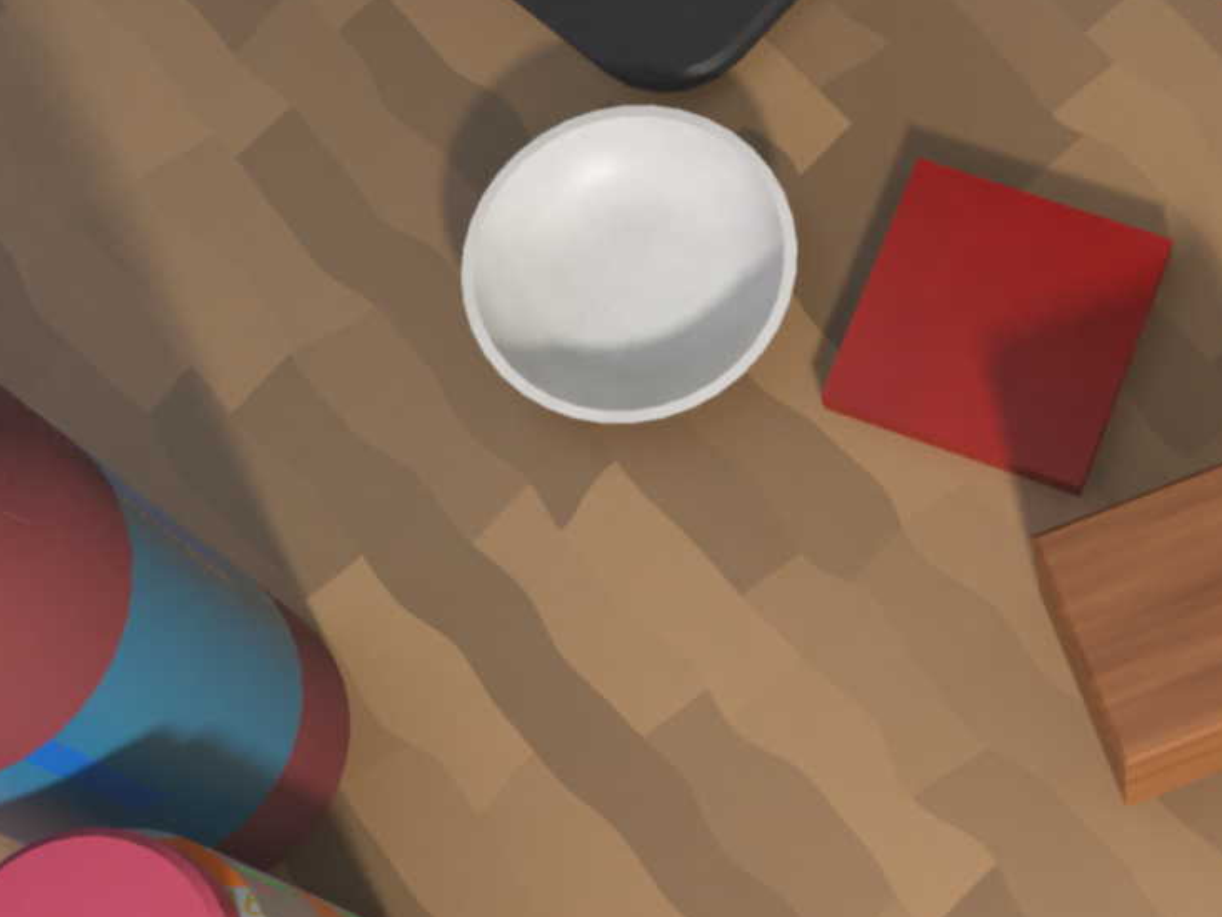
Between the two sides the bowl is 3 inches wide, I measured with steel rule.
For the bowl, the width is 3 inches.
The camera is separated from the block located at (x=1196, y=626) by 21 inches.
